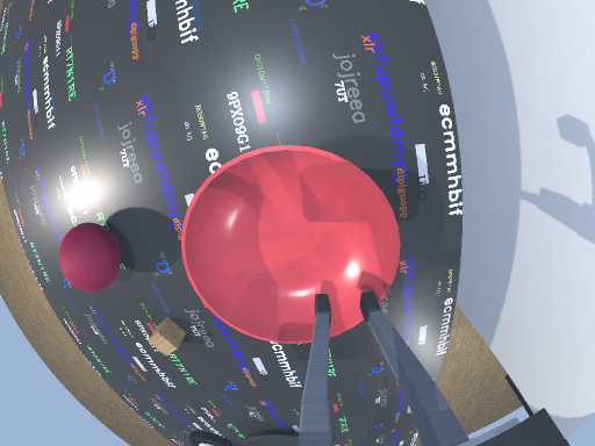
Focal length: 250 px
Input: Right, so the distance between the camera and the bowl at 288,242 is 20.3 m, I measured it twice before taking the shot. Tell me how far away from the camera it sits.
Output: About 20.3 cm, going by the photo. Is 20.3 m a typo?
